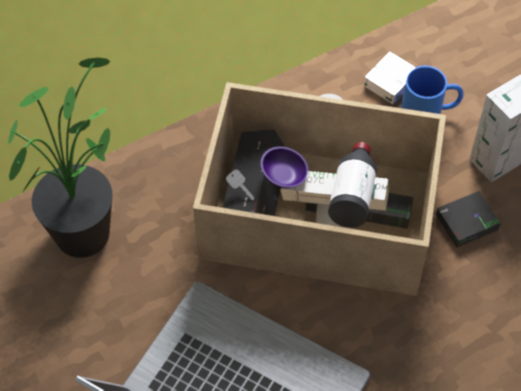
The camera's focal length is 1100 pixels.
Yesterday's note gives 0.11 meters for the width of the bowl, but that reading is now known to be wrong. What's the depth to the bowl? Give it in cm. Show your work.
True size: about 8.2 cm
Edge pixels: (262, 156), (305, 178)
Size in pixels = sqrt((305 - 262)^2 + (178 - 156)^2) = 48 px
Depth = focal length * true size / size in pixels = 1100 * 8.2 / 48 = 187.9 cm
